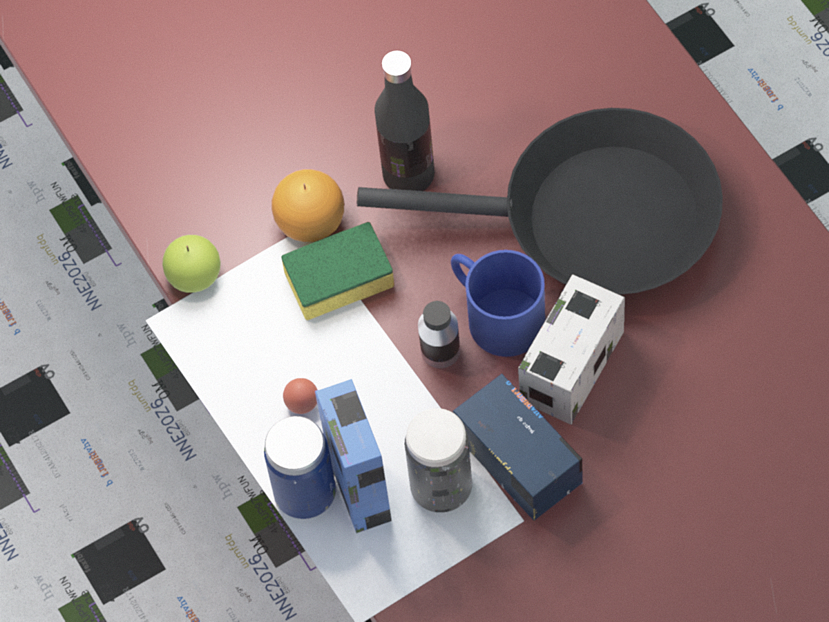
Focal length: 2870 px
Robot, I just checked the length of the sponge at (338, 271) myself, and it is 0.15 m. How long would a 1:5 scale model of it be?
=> 0.03 m
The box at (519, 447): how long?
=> Roughly 0.2 m
